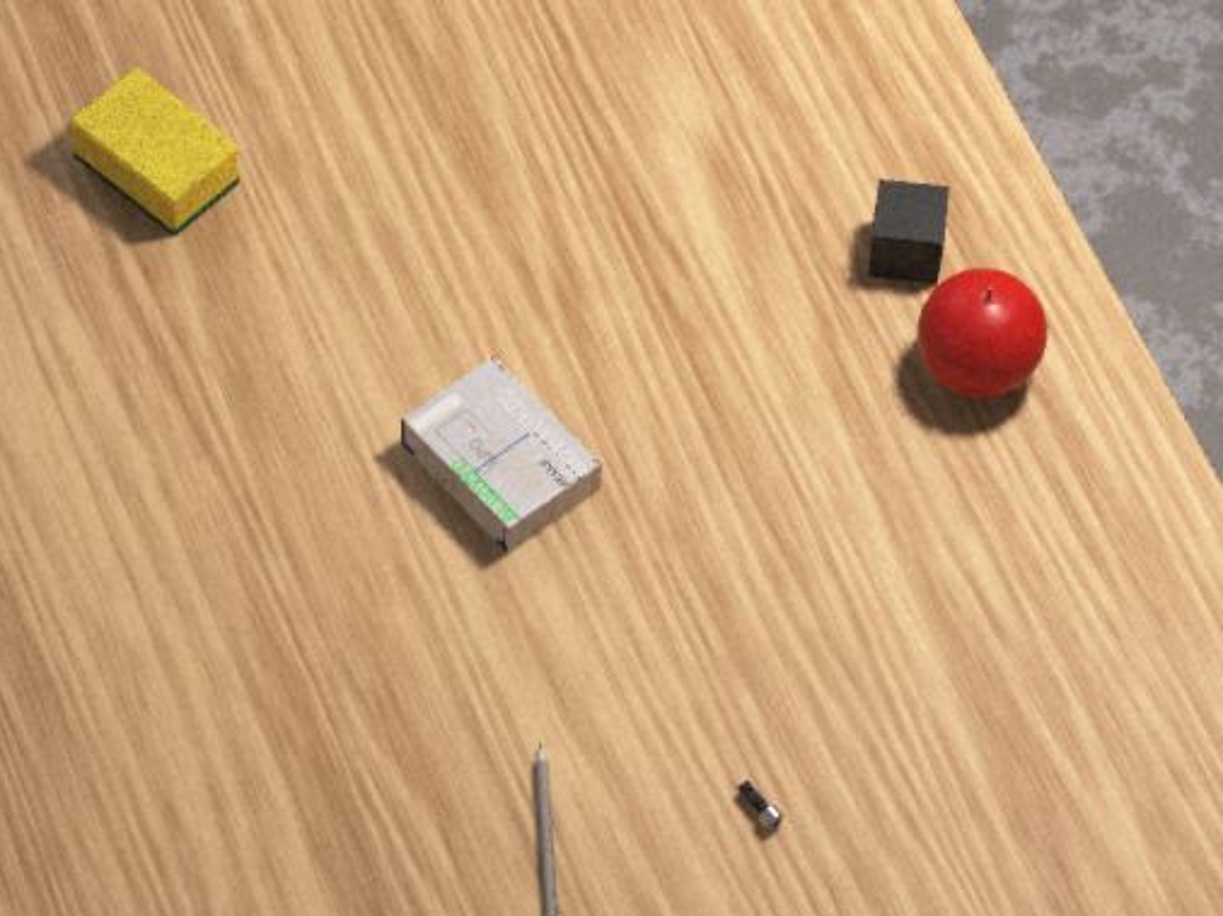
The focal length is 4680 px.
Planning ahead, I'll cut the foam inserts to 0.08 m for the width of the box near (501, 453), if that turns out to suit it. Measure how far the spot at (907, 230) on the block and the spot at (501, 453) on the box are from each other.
0.28 m
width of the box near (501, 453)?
0.1 m
